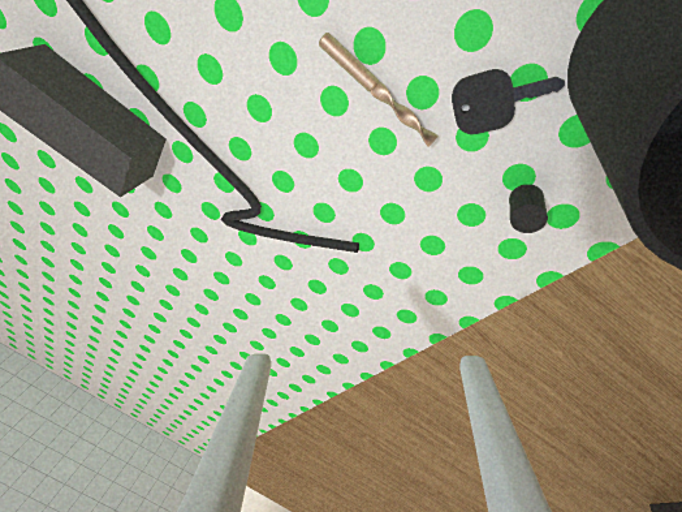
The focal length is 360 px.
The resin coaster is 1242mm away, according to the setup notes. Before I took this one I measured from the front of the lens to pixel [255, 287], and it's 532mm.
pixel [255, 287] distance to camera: 532mm
